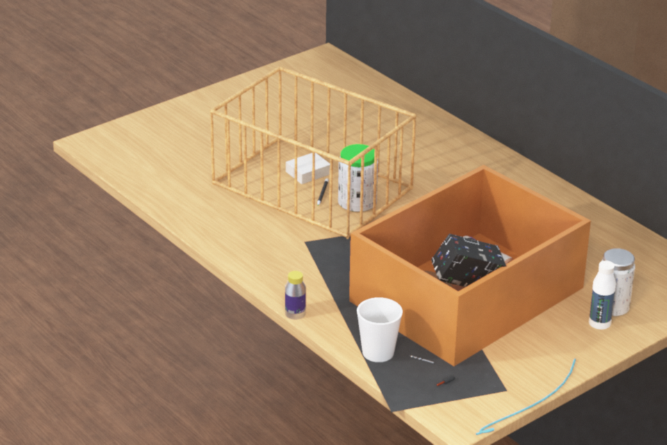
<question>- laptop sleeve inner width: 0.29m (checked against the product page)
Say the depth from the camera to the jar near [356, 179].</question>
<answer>about 3.86m</answer>
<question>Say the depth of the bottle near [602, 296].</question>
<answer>about 3.51m</answer>
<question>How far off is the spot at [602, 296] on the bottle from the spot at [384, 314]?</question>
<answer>about 0.45m</answer>
